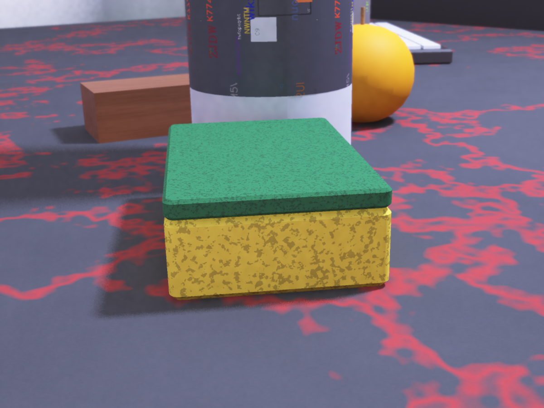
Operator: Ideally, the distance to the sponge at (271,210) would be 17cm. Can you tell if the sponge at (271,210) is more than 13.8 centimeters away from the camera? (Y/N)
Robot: Y
